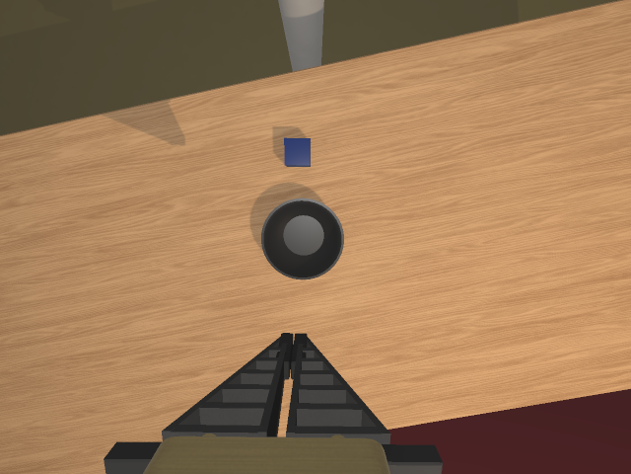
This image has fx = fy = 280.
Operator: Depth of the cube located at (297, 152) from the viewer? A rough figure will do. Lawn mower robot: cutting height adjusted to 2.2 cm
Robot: around 32 cm
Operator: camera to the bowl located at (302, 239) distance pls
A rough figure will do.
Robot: around 37 cm
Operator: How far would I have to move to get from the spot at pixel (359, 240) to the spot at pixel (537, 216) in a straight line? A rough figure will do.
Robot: around 24 cm
